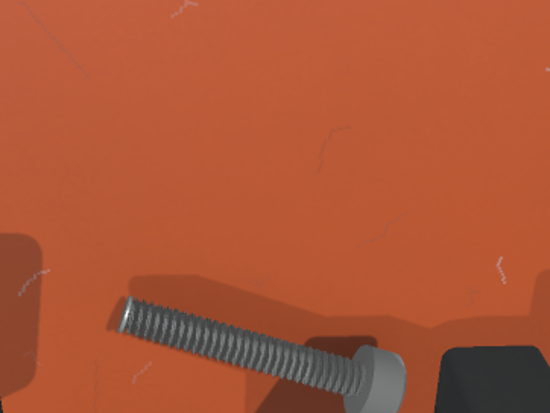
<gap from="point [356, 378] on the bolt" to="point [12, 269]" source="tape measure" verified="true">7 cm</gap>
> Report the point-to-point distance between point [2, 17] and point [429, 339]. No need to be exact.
10 cm
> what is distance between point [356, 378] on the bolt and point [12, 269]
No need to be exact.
7 cm
